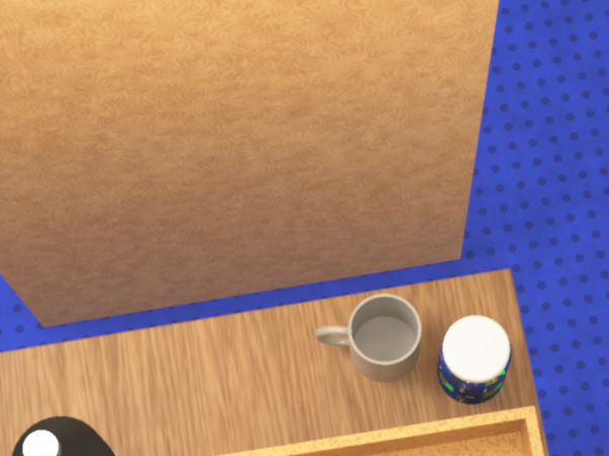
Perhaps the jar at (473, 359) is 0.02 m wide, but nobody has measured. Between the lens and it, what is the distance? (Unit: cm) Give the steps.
Real span ~ 7.1 cm
Edge pixels: (440, 348), (506, 371)
Apparent span = sqrt((506 - 440)**2 + (371 - 348)**2) = 70 px
Focal length ~ 1580 px
Distance from the camera = focal length * real span / apparent span = 1580 * 7.1 / 70 = 160.3 cm
